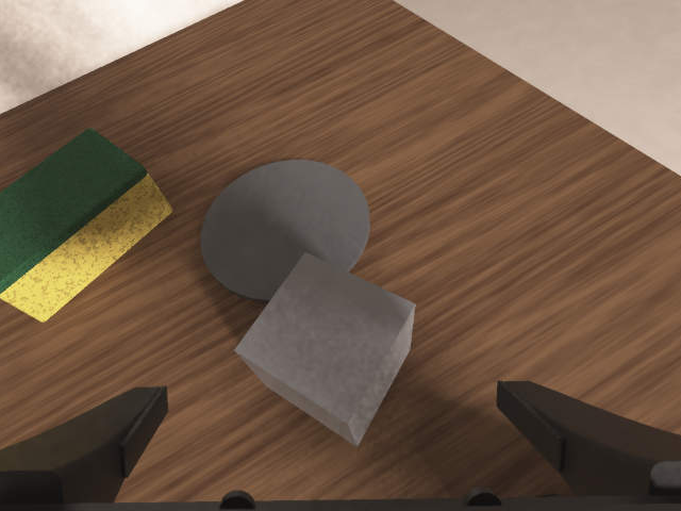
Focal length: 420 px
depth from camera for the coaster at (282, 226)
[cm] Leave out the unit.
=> 24
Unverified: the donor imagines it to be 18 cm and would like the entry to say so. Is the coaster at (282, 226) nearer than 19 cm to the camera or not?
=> nope
